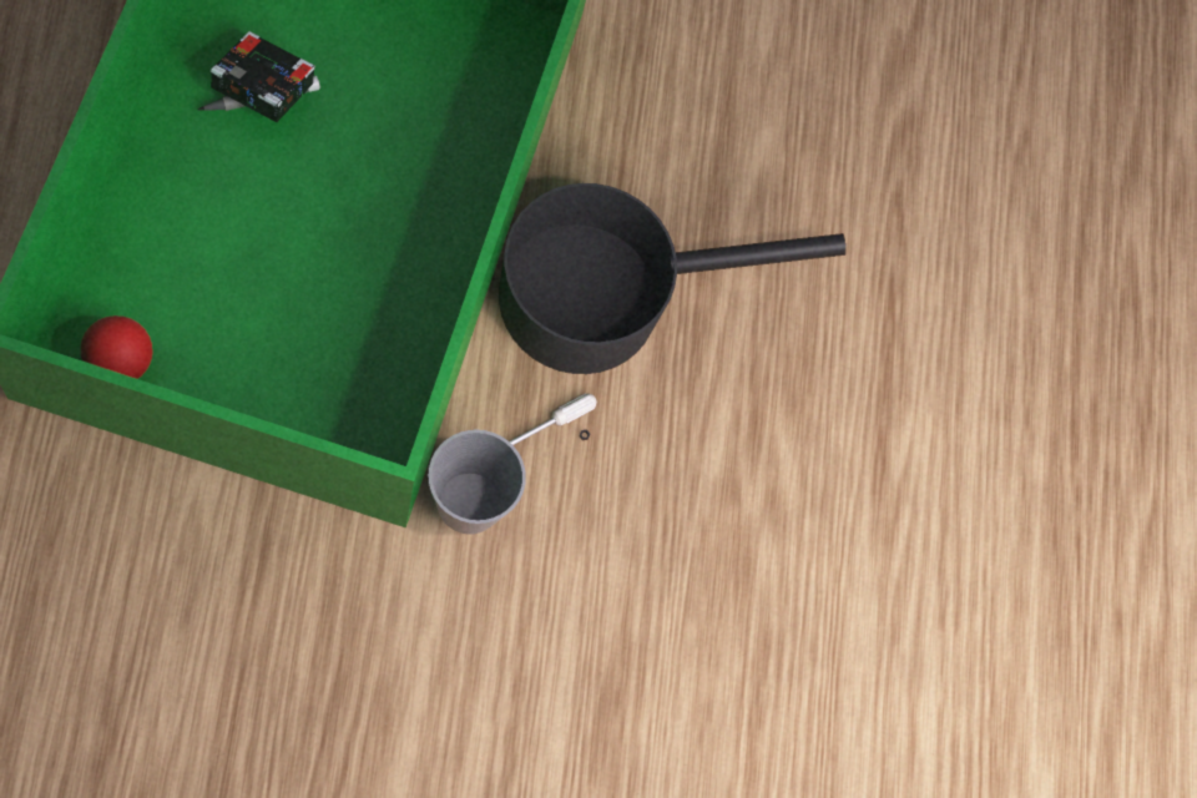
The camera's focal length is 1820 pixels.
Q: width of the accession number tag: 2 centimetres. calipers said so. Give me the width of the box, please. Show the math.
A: Distance ≈ 183.4 cm
Endpoints: (223, 56), (300, 97)
Apparent size = √((300 - 223)² + (97 - 56)²) = 87 px
Physical size = distance · apparent size / focal length = 183.4 · 87 / 1820 = 8.8 cm
